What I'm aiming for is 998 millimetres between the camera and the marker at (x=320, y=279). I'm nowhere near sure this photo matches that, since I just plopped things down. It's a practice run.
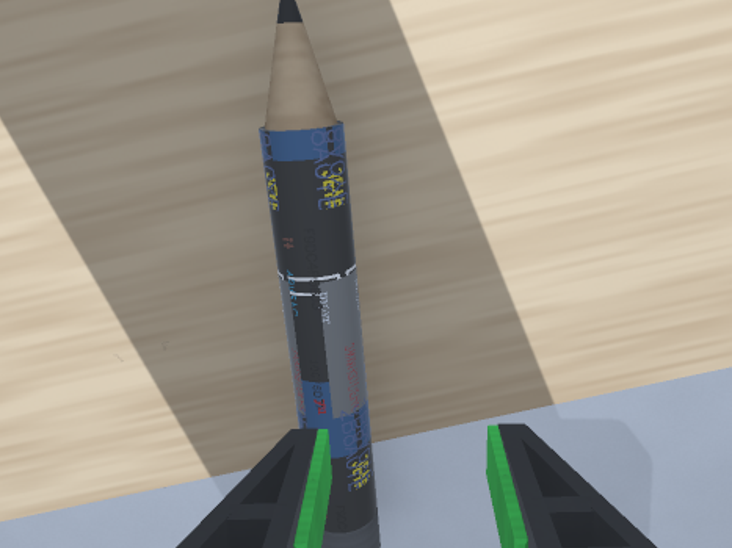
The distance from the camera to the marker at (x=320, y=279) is 139 millimetres.
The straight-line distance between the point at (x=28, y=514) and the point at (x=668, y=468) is 188 millimetres.
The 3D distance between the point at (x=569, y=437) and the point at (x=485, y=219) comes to 71 millimetres.
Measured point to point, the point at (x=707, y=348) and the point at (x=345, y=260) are 103 millimetres apart.
